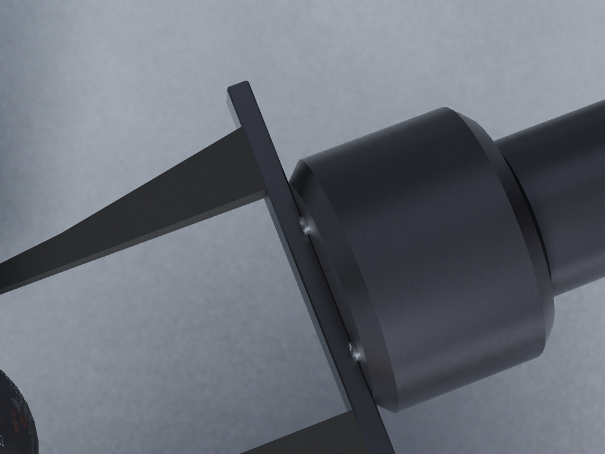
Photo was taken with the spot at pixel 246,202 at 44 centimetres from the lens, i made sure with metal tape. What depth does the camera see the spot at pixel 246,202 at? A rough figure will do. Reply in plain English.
Seen from the camera, the spot at pixel 246,202 lies at a depth of 44 centimetres.
